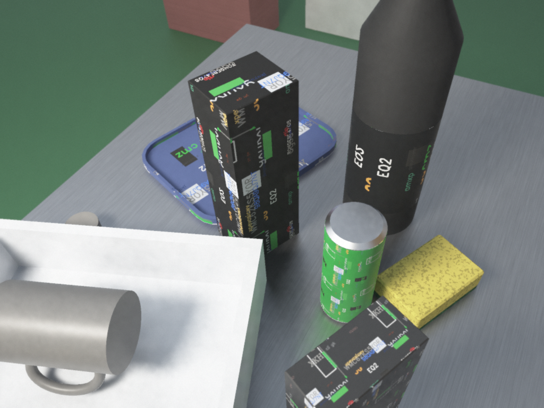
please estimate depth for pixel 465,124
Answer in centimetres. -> ~69 cm
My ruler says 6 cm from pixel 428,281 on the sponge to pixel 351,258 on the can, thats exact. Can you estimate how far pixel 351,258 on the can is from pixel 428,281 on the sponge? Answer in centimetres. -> 6 cm
